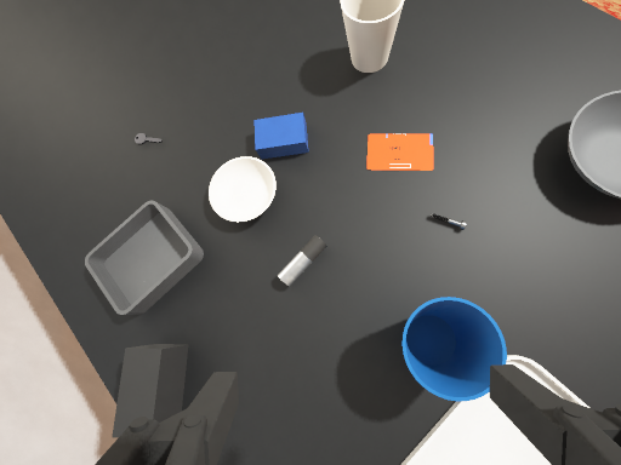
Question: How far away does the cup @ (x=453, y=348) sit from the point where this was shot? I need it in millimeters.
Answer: 357 millimeters

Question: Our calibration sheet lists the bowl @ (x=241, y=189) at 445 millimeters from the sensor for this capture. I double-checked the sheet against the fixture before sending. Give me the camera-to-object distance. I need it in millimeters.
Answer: 445 millimeters

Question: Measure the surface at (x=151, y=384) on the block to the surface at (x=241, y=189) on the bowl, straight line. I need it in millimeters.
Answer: 258 millimeters

